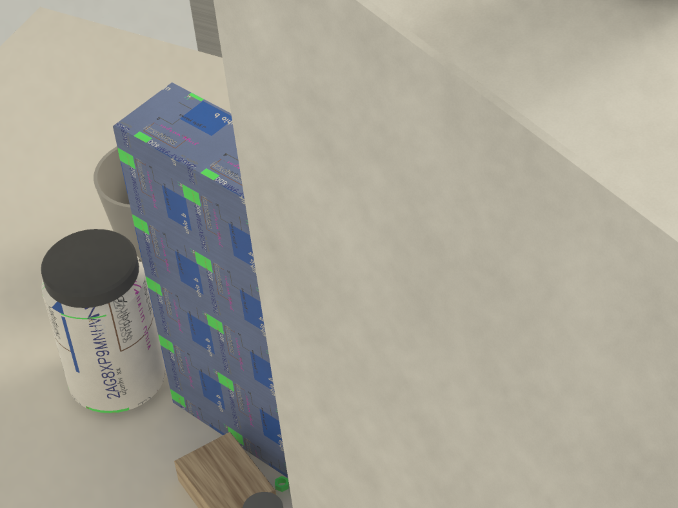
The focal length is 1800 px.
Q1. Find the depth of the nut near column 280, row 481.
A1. 51 in.

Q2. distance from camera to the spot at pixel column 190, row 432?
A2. 53 in.

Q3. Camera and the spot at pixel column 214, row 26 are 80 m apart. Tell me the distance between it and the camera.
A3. About 80 in, going by the photo. Is 80 m a typo?

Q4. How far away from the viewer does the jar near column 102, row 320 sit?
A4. 51 in.

